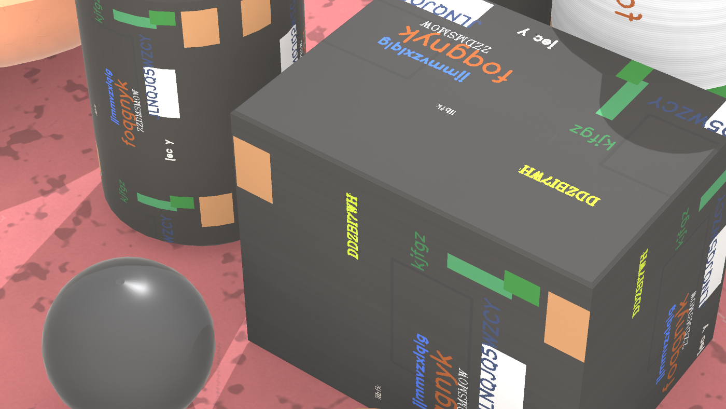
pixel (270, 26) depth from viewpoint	43.4 centimetres
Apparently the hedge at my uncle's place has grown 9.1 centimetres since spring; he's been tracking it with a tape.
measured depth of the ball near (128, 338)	40.2 centimetres
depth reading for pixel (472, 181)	38 centimetres
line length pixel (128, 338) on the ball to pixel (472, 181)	9.1 centimetres
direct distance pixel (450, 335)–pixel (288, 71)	7.5 centimetres
